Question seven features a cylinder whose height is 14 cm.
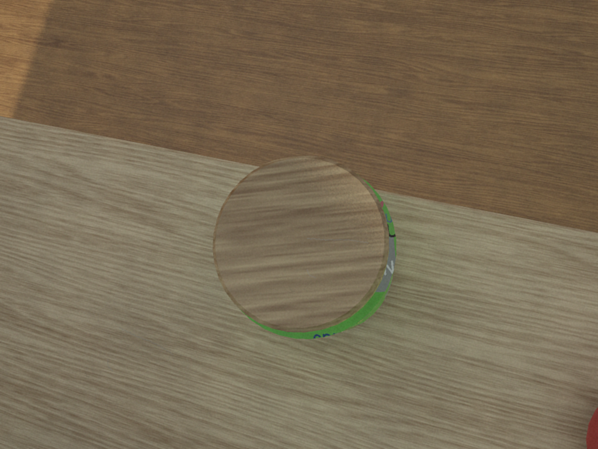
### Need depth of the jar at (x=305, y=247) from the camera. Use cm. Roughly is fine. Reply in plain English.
Along the camera's viewing axis, the jar at (x=305, y=247) is 22 cm out.

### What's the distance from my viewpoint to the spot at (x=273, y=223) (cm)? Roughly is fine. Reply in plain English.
Relative to the camera, the spot at (x=273, y=223) sits at a depth of 22 cm.

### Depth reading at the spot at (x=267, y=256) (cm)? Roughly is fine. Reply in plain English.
Relative to the camera, the spot at (x=267, y=256) sits at a depth of 22 cm.

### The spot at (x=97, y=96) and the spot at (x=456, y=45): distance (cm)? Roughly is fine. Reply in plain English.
Between the spot at (x=97, y=96) and the spot at (x=456, y=45), the distance is 83 cm.

